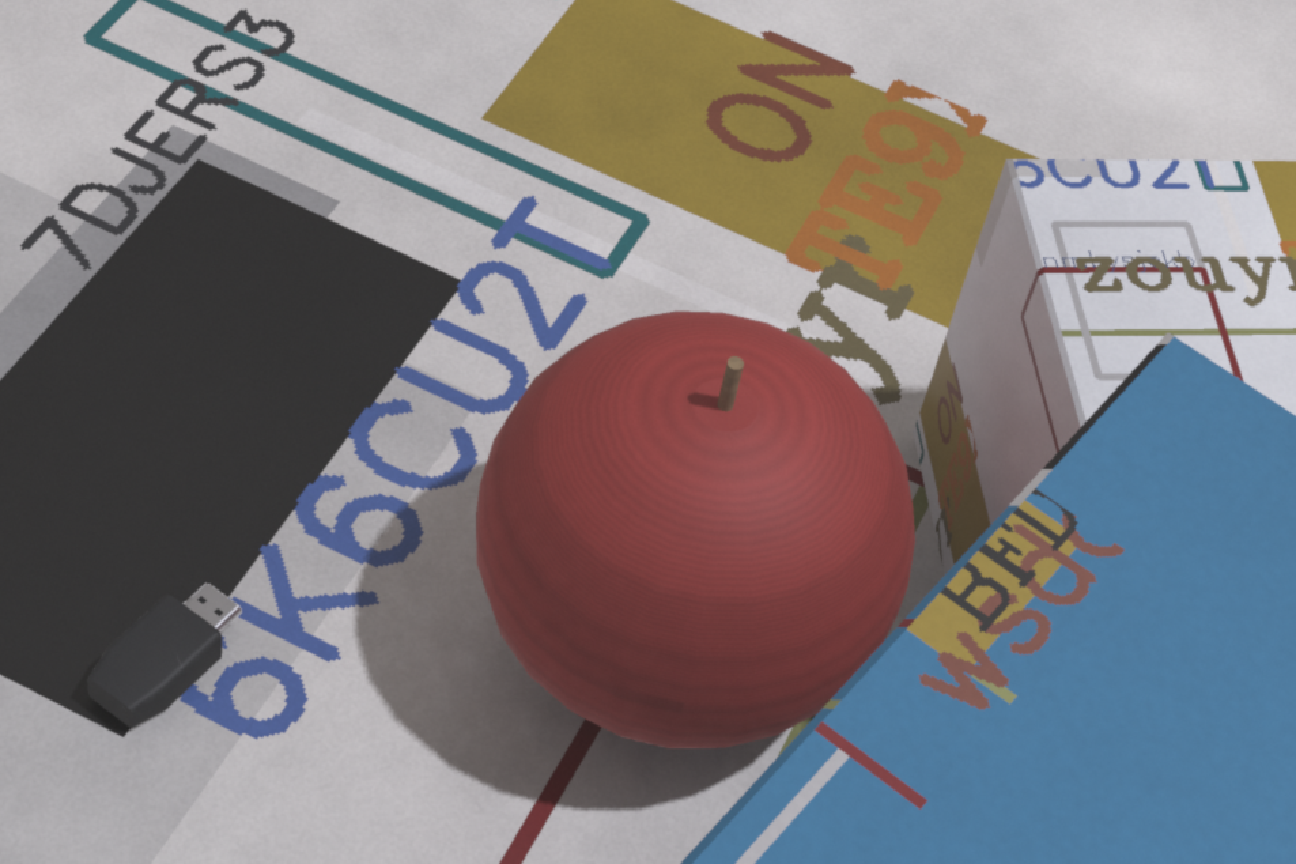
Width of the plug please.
About 14 mm

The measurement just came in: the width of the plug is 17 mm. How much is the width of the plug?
17 mm

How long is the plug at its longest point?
About 34 mm

